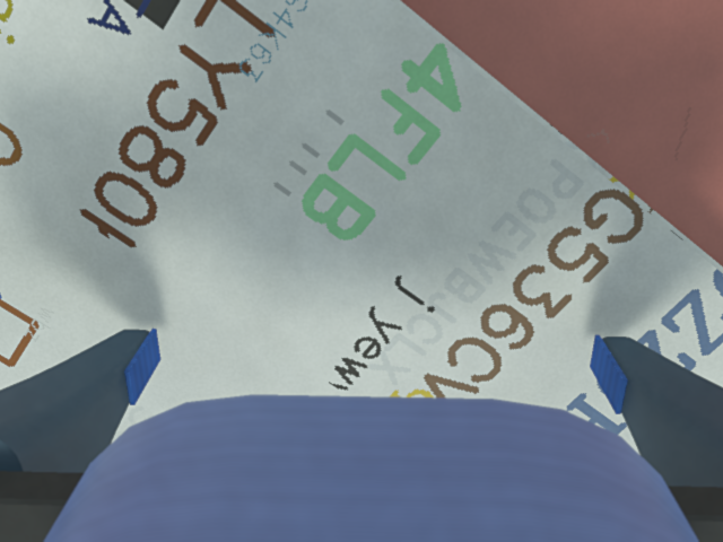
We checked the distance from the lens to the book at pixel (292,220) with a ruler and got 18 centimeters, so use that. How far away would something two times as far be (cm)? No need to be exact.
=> 36
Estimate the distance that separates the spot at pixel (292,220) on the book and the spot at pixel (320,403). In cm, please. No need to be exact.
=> 9
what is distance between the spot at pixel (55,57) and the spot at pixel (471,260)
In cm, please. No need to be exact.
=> 12
